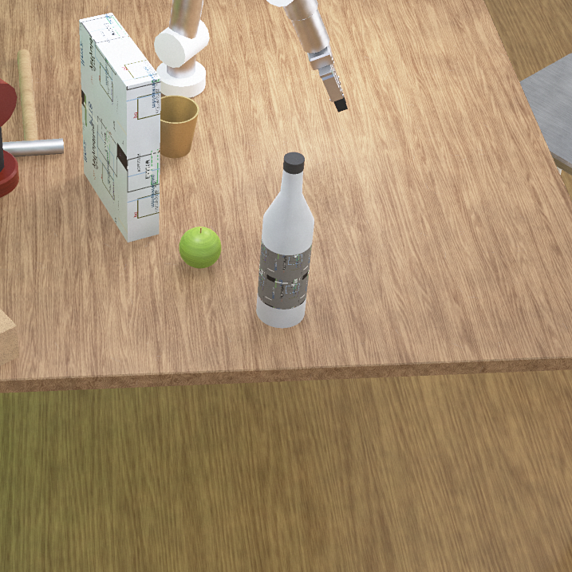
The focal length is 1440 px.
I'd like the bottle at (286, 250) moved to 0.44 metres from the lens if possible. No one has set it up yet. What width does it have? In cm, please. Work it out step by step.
Depth: about 213.2 cm
Endpoints: (262, 238), (312, 241)
Span in pixels = sqrt((312 - 262)^2 + (241 - 238)^2) = 50 px
Physical span = depth * span in pixels / focal length = 213.2 * 50 / 1440 = 7.4 cm
